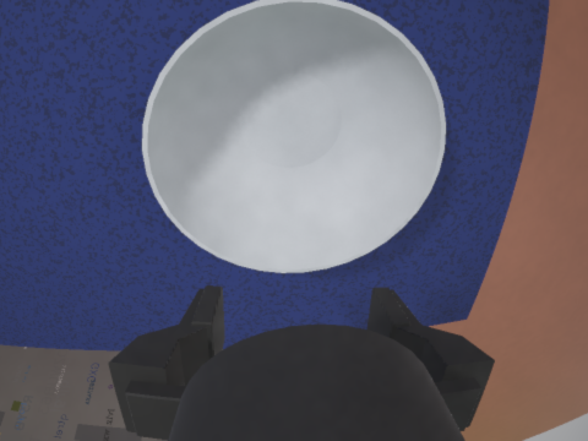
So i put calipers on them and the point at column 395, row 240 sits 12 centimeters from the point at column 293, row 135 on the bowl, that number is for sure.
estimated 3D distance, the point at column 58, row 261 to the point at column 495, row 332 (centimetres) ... 193.3
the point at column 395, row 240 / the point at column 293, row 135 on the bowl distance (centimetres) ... 12
